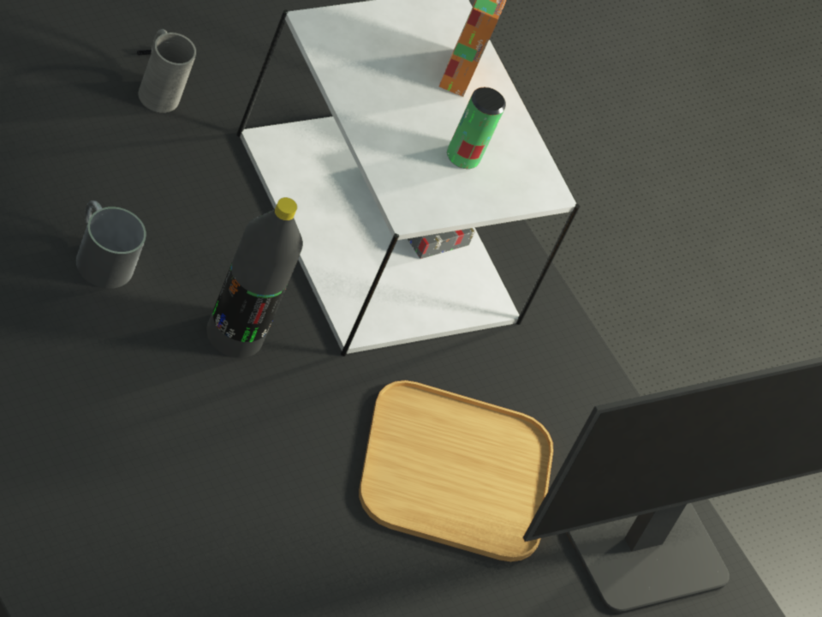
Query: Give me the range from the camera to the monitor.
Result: roughly 5.04 meters
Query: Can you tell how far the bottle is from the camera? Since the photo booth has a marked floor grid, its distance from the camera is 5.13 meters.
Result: 5.13 meters
